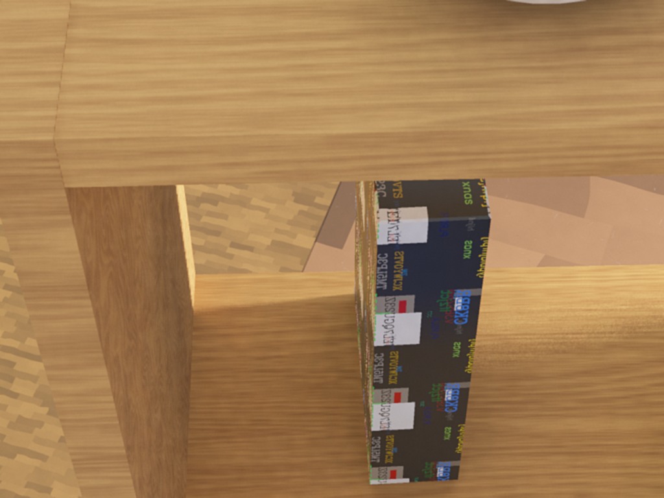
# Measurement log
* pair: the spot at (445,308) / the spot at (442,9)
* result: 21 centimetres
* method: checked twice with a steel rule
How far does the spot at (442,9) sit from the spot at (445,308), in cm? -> 21 centimetres
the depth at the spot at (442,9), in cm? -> approx. 38.7 centimetres
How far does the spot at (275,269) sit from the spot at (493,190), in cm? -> approx. 123.5 centimetres
